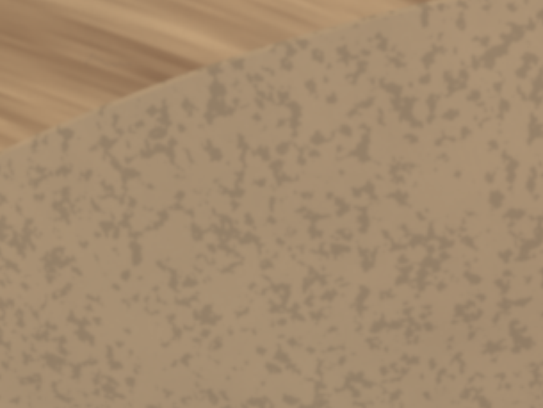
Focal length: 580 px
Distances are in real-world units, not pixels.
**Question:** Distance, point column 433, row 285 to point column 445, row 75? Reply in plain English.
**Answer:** Estimated: 3.6 centimetres.

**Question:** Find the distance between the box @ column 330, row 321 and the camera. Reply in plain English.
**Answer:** 10.1 centimetres from the camera.

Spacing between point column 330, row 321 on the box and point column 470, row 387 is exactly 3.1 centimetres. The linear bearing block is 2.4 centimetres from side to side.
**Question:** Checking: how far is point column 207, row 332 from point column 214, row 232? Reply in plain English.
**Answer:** I get 1.9 centimetres.

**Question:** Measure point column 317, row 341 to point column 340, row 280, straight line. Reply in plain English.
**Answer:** 1.3 centimetres

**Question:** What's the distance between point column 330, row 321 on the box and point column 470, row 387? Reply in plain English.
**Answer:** According to the information above, 3.1 centimetres.

